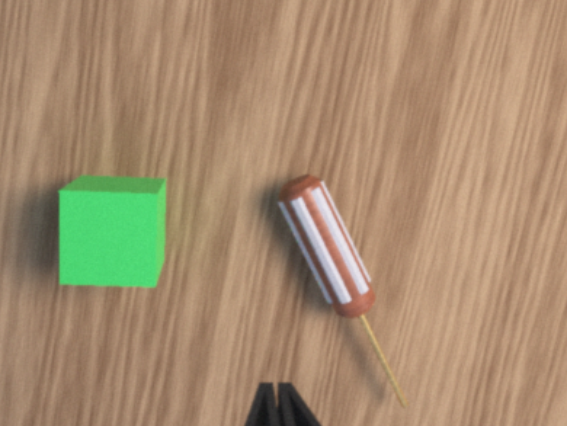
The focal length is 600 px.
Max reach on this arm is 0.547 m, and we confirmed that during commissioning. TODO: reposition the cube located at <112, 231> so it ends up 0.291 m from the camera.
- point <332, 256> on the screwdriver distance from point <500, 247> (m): 0.087
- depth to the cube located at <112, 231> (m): 0.235
